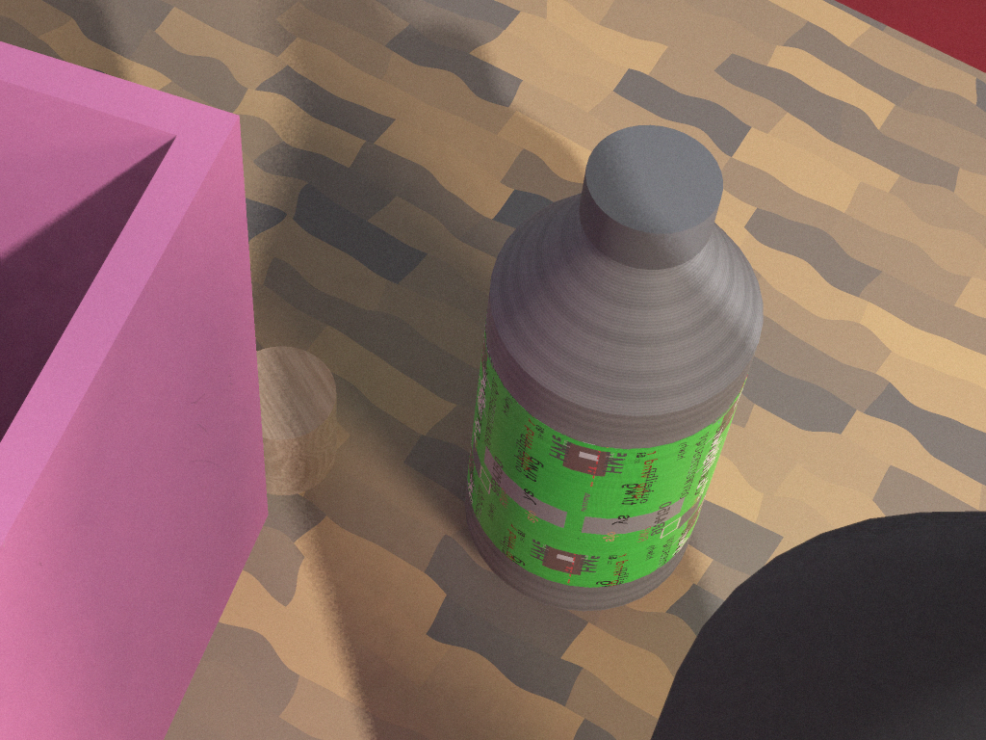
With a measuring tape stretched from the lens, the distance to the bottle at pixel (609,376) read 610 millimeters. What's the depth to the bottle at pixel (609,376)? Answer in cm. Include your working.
Distance = 61.0 cm (from the question)
So the depth is 61.0 cm.
